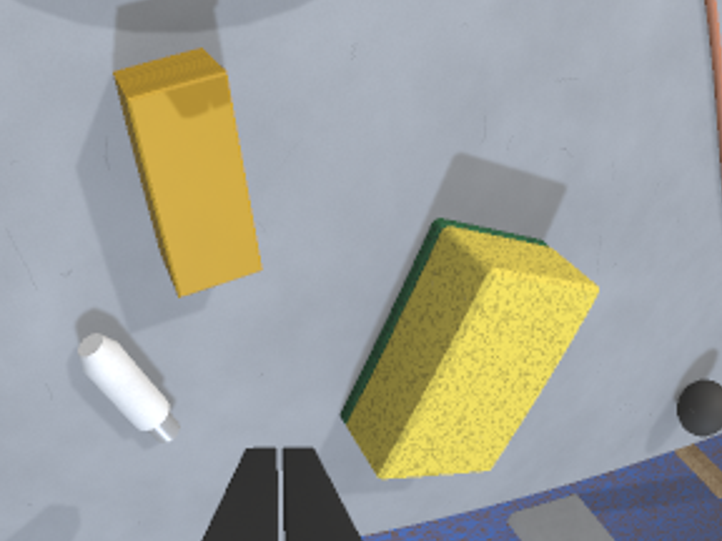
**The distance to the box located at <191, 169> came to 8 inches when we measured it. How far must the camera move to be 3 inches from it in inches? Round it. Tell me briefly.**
That comes to 5 inches.

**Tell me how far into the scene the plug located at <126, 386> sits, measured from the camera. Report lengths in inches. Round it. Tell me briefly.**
It's 10 inches away.

